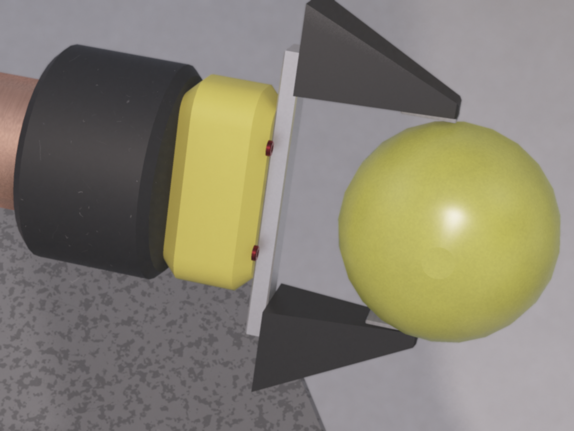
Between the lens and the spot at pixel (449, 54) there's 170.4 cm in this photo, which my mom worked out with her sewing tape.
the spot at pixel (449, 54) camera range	170.4 cm
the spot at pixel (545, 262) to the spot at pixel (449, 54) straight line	136.6 cm
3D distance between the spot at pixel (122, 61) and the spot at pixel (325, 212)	118.8 cm
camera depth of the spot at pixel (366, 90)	36.9 cm
